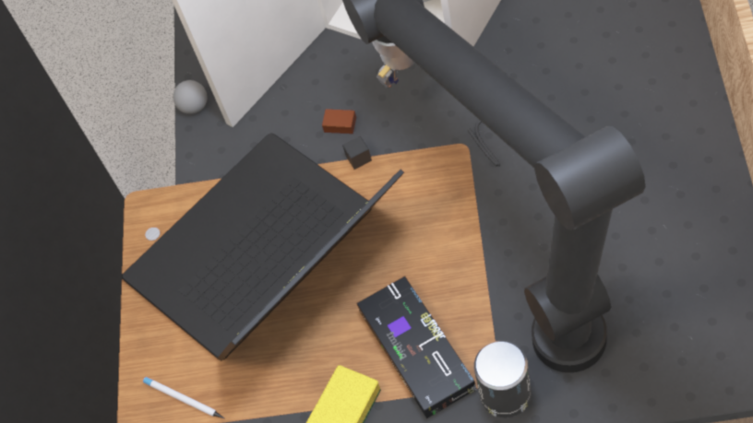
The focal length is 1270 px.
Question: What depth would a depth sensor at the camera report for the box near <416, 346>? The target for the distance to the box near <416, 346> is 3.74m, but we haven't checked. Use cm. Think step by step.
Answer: Real span ≈ 8.5 cm
Edges: (391, 361), (441, 330)
Span in pixels = √((441 - 391)² + (361 - 330)²) = 59 px
Distance from the camera = focal length × real span / span in pixels = 1270 × 8.5 / 59 = 183.0 cm
